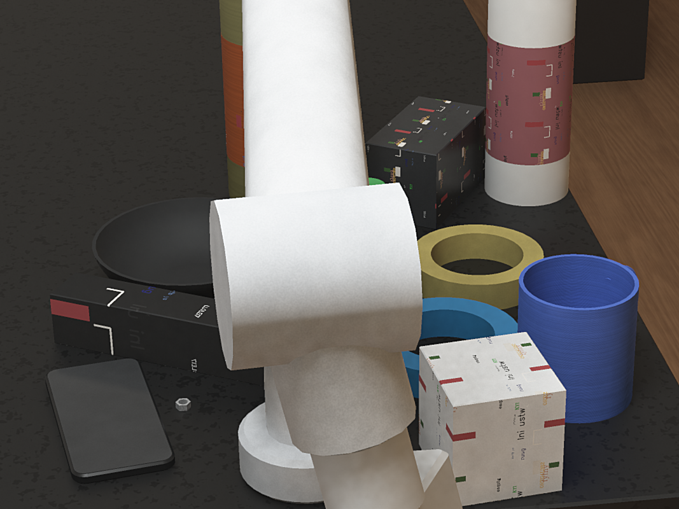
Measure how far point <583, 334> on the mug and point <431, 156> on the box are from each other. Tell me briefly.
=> The distance is about 33.1 centimetres.
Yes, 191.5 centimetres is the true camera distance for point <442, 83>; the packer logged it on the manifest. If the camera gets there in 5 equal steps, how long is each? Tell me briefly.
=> Going by the figure you gave, it's 38.3 centimetres.
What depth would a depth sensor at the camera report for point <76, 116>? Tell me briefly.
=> 185.3 centimetres.
